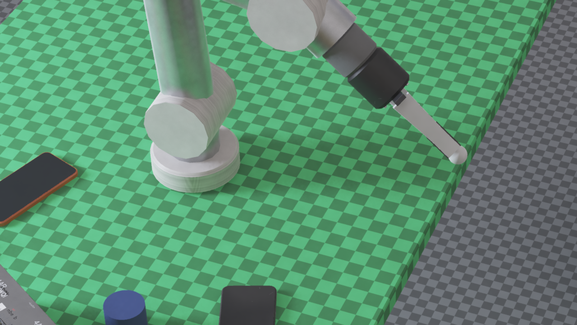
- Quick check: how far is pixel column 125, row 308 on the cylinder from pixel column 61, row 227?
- 0.7 feet
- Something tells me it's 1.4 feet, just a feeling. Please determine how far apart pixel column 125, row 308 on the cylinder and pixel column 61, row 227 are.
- 0.7 feet
